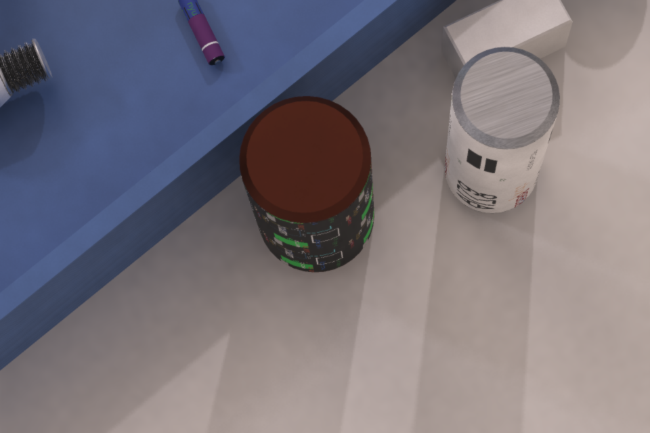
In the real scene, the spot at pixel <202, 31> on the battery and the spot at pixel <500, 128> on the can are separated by 8.9 in, point to point.
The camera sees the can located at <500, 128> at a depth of 31 in.
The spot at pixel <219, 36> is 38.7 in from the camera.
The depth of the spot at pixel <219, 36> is 38.7 in.
